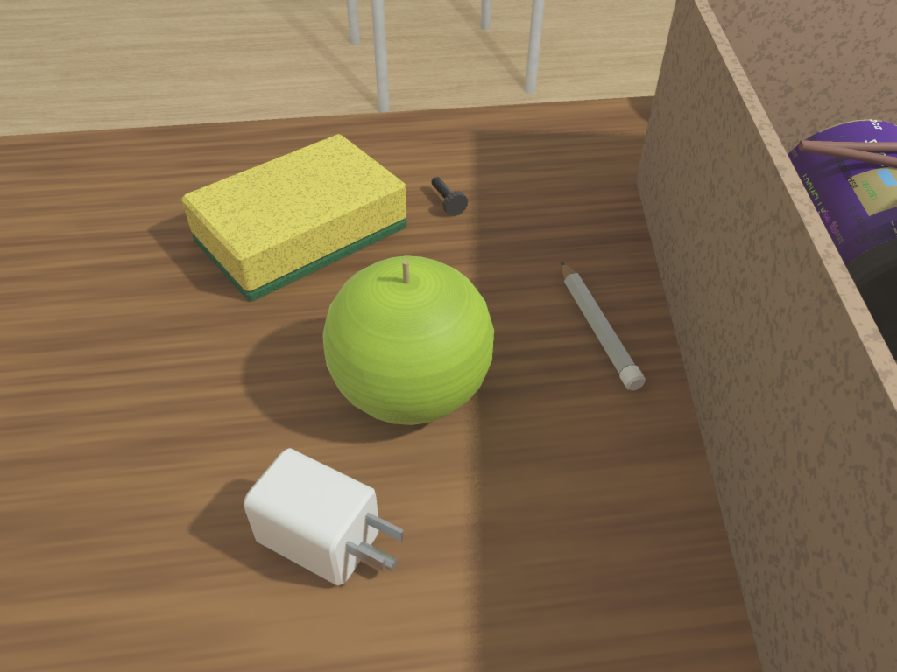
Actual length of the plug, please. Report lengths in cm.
5.8 cm
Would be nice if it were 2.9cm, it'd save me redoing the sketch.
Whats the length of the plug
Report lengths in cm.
5.8 cm
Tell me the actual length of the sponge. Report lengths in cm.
10.5 cm
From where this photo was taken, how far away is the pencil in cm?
35.5 cm
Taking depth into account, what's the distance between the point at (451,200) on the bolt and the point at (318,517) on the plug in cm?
21.8 cm
